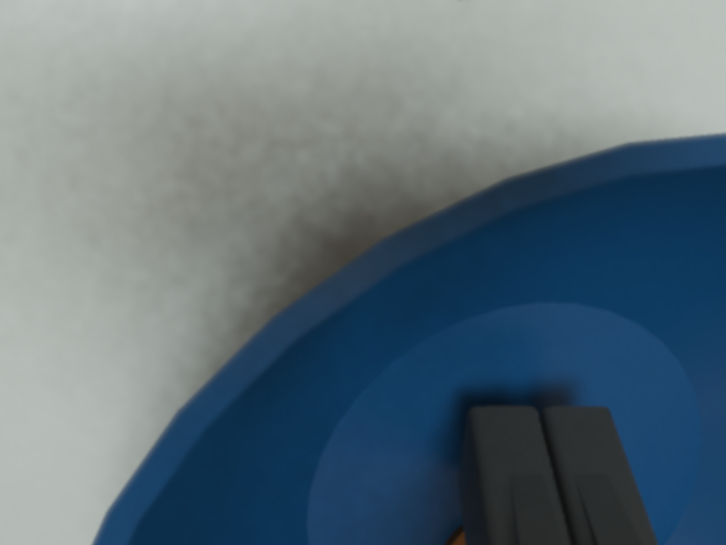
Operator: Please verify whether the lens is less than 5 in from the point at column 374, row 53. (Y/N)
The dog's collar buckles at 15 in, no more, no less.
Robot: Y.
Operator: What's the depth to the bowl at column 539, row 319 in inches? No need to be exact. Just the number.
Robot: 4
